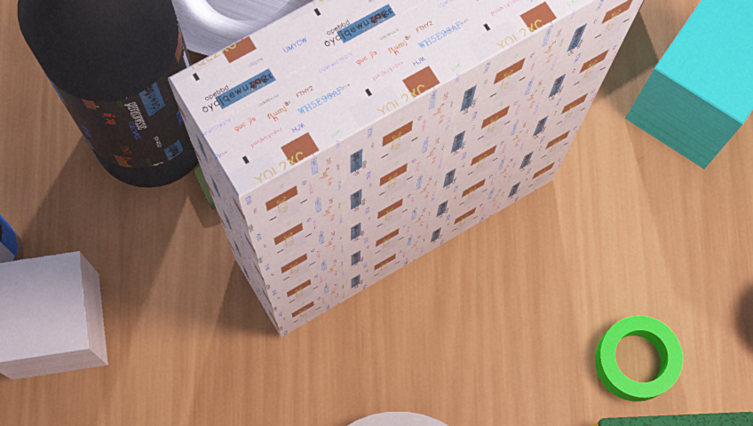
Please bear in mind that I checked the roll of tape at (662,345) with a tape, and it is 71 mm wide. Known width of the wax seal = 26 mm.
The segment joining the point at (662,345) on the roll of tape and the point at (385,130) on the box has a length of 434 mm.
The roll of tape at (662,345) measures 71 mm across.
